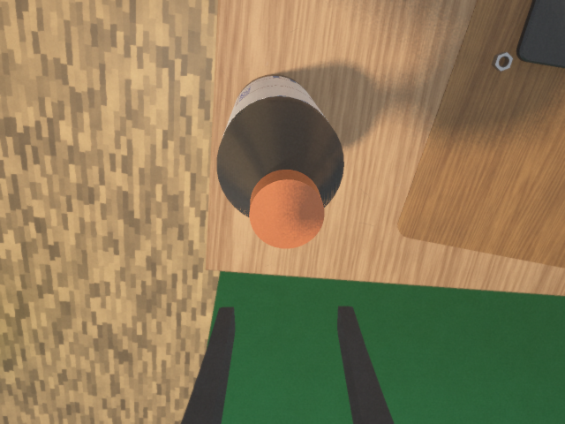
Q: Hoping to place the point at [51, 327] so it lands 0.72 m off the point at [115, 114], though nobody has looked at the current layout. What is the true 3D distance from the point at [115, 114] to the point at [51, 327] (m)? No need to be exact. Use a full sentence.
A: Measured in 3D, the distance from the point at [115, 114] to the point at [51, 327] is 0.77 m.
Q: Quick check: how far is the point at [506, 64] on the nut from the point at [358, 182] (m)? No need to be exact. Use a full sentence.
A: Between the point at [506, 64] on the nut and the point at [358, 182], the distance is 0.15 m.
